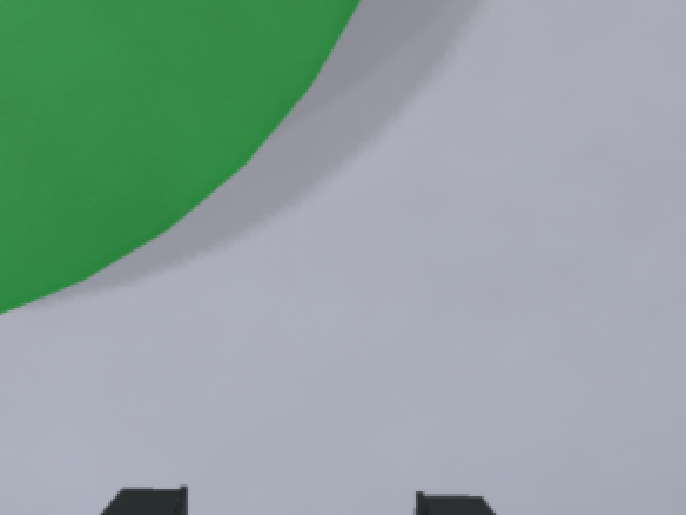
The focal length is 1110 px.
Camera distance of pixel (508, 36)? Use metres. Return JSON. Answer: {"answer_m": 0.209}
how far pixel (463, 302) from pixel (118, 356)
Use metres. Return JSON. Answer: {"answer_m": 0.079}
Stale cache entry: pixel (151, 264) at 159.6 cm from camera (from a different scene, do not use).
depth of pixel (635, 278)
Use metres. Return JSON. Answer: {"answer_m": 0.258}
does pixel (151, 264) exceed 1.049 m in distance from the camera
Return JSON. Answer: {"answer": false}
